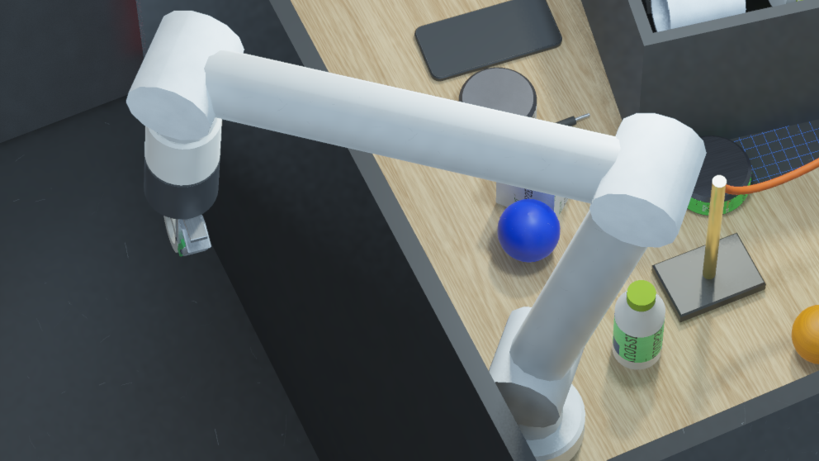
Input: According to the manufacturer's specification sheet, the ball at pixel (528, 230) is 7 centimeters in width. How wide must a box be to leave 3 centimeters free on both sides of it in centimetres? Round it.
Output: 13 centimeters
